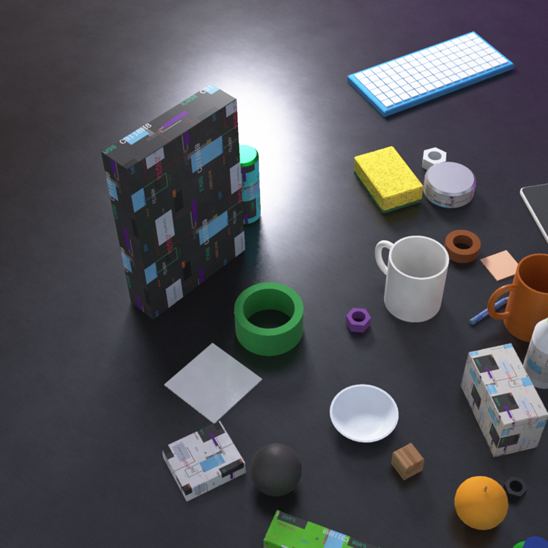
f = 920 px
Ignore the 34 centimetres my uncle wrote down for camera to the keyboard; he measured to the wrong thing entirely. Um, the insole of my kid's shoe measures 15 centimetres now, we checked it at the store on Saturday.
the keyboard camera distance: 177 centimetres
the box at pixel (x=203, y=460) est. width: 9 centimetres
